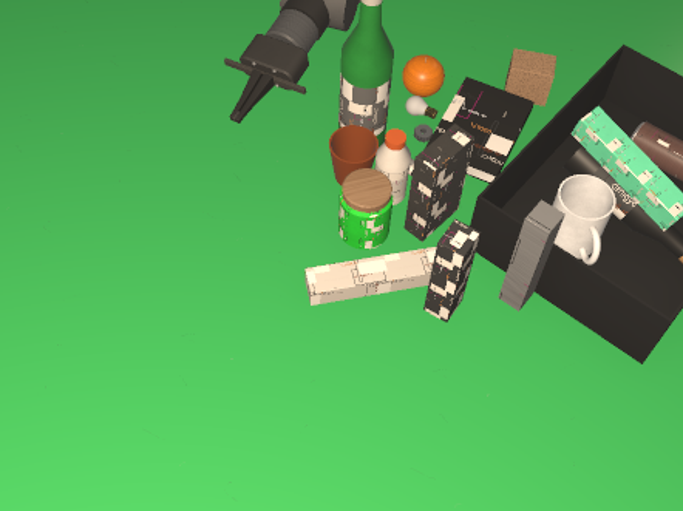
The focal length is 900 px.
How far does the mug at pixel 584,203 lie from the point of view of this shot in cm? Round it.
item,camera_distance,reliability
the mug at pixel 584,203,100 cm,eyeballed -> 133 cm.
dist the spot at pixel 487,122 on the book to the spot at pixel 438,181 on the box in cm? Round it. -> 26 cm
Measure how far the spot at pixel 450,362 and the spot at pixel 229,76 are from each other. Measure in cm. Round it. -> Around 62 cm, point to point.
